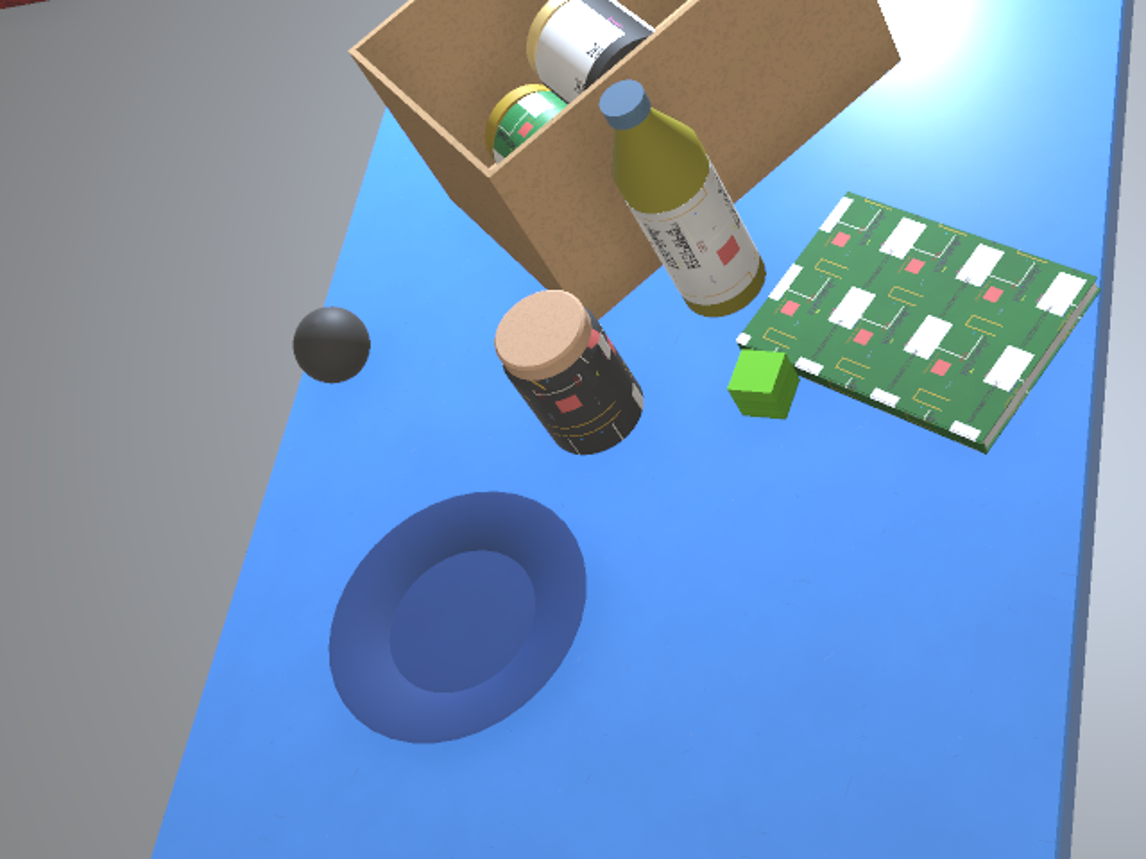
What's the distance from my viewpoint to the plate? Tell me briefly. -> 1.37 meters, roughly.
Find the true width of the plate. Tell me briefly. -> Just about 0.19 meters.
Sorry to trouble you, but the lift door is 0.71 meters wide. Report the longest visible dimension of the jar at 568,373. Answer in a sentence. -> I make the jar at 568,373 about 0.12 meters.
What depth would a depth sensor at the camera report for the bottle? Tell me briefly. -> About 1.34 meters.
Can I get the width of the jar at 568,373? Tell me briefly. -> Just about 0.07 meters.
